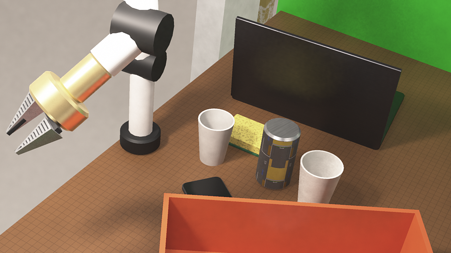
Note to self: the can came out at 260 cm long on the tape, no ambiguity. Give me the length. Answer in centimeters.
Roughly 13.2 cm. The 260 cm figure must have the wrong number or unit.
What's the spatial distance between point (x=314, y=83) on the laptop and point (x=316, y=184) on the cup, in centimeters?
~25.7 cm
